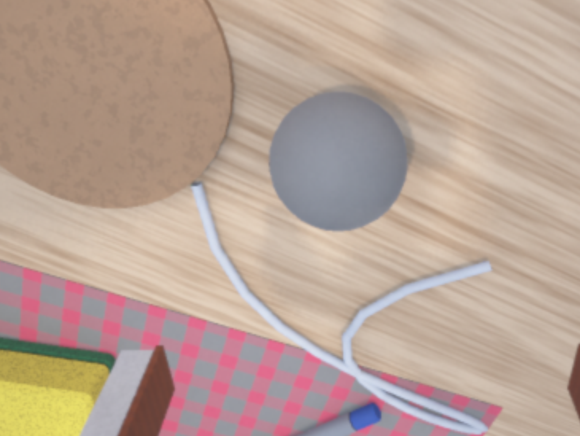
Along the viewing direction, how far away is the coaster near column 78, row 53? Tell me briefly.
19cm, roughly.
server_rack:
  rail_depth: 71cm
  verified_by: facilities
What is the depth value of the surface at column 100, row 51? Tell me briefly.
Roughly 18.9cm from the viewpoint.
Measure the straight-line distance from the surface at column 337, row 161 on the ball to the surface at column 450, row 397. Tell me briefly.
Estimated: 14.4cm.
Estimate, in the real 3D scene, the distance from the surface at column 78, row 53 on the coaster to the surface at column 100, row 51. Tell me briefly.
About 0.7cm, straight-line.
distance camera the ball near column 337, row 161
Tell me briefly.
About 15.5cm from the camera.
